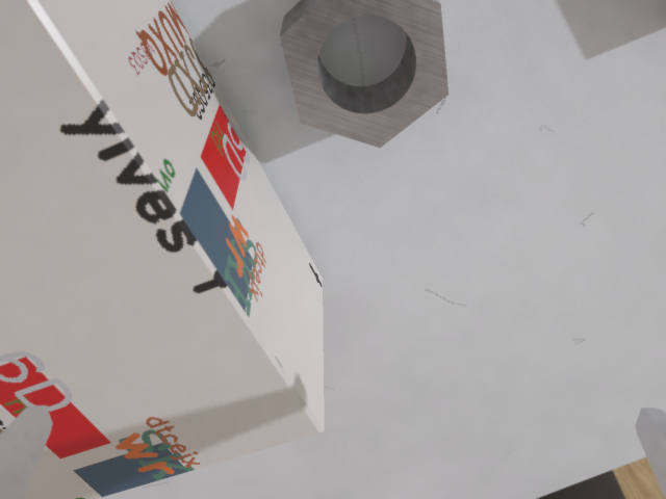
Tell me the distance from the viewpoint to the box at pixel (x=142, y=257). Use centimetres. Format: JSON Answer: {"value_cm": 10.2}
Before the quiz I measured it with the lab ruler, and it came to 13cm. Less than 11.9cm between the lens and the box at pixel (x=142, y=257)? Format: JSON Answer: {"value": false}
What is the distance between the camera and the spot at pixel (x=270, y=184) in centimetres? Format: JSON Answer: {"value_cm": 19.8}
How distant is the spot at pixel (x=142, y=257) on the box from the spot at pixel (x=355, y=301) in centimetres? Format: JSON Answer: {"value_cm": 11.3}
